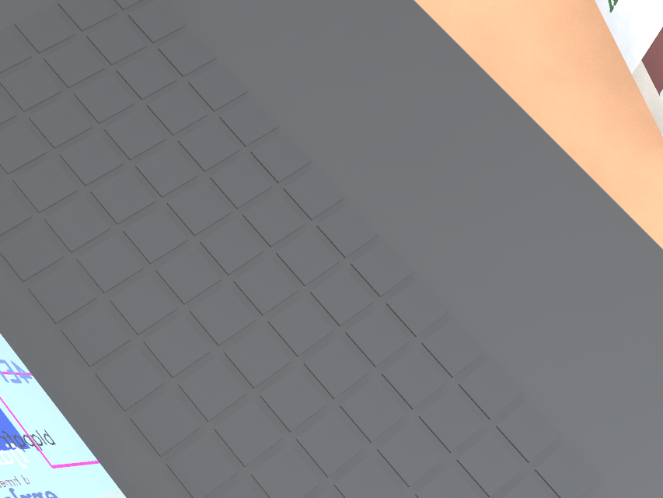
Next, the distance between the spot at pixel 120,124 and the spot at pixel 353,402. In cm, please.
13.3 centimeters
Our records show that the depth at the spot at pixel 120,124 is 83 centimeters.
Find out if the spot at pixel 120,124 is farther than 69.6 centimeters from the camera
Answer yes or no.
Yes
